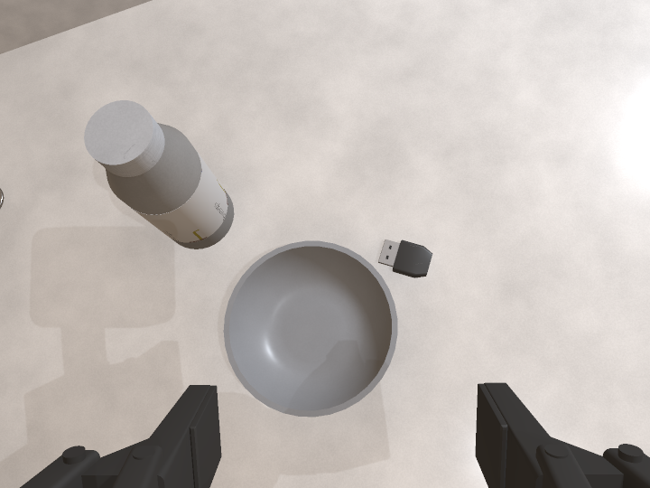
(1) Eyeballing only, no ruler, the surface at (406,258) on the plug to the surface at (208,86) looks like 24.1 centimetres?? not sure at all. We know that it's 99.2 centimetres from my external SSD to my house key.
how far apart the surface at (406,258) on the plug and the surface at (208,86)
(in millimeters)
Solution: 174
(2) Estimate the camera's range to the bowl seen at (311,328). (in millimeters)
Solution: 300
